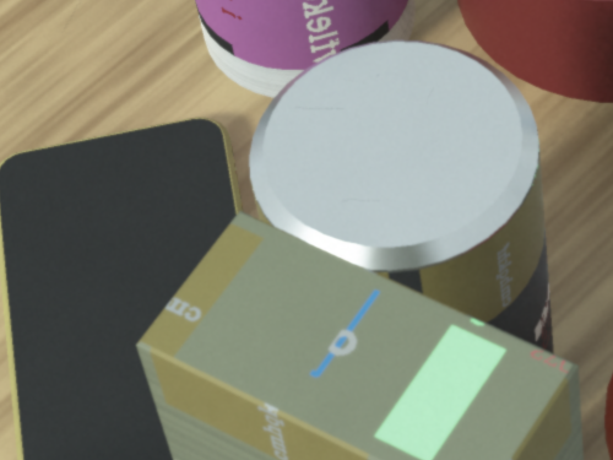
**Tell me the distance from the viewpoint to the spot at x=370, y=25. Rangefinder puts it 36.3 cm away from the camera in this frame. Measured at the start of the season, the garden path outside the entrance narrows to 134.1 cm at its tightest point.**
36.3 cm.

